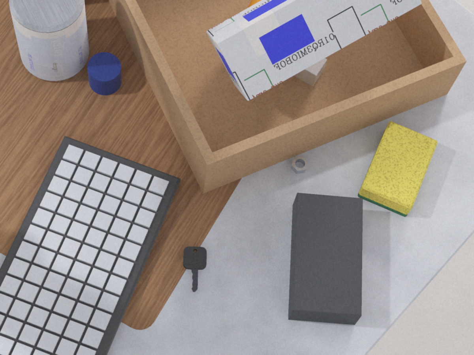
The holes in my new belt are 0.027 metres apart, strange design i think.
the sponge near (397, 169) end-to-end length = 0.09 metres.
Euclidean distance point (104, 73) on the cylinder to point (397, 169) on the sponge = 0.324 metres.
